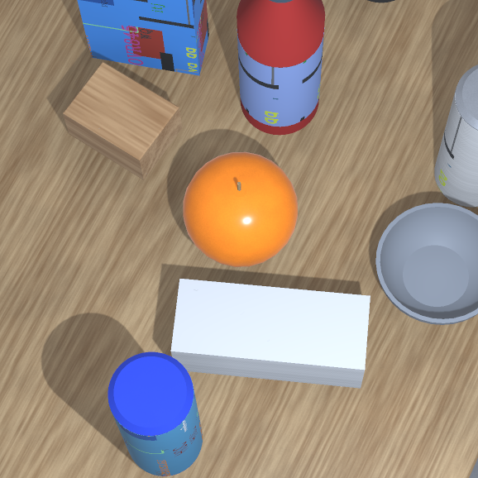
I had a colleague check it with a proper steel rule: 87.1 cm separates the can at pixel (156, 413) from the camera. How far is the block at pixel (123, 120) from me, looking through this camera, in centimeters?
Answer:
104.7
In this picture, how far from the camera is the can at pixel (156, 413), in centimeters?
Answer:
87.1
